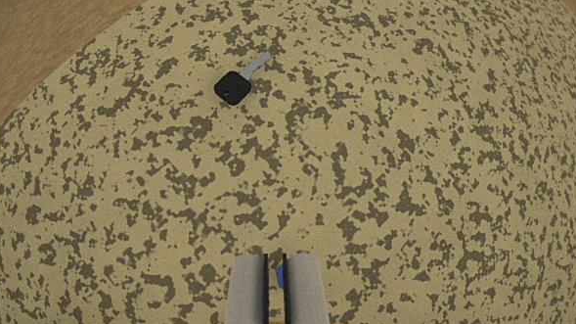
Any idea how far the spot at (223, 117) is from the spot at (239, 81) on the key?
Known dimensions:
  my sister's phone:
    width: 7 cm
3 cm

